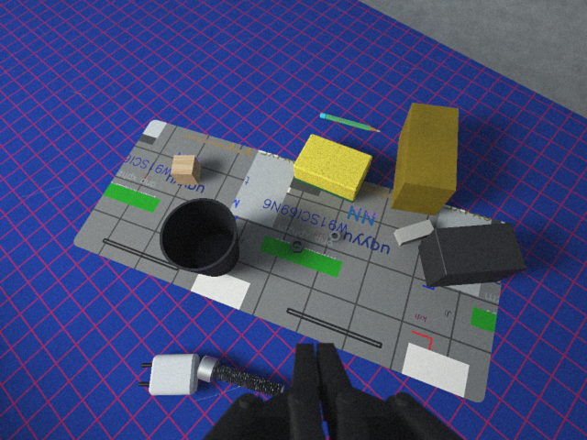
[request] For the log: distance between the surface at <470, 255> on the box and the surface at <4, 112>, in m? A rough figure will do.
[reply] 0.71 m
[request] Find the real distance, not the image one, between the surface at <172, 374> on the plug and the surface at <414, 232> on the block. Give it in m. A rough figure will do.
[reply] 0.32 m
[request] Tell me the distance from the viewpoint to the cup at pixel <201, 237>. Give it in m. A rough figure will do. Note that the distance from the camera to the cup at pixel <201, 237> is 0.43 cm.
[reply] About 0.43 m, going by the photo. Is 0.43 cm a typo?
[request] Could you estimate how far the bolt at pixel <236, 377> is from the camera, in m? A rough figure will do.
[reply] 0.36 m
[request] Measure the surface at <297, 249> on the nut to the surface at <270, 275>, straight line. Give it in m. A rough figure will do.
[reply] 0.05 m
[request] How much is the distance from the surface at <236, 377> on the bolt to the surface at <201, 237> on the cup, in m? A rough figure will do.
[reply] 0.17 m
